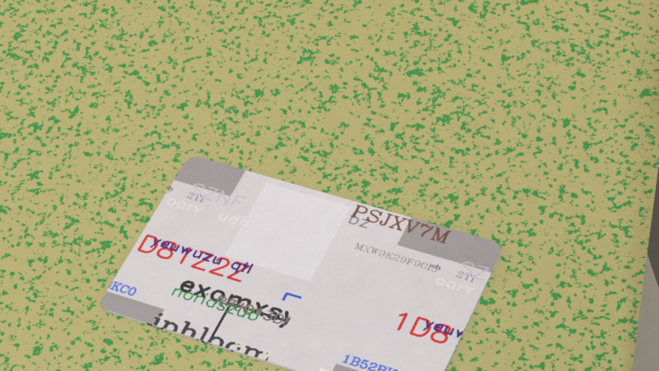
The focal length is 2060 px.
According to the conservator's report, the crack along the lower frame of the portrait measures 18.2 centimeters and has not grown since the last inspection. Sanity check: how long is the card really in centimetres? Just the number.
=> 8.6
